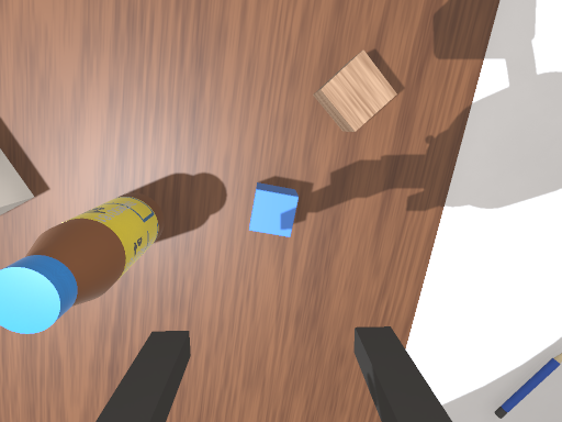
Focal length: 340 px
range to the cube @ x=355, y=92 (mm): 211
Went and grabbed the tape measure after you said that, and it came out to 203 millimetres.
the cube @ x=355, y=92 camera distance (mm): 203
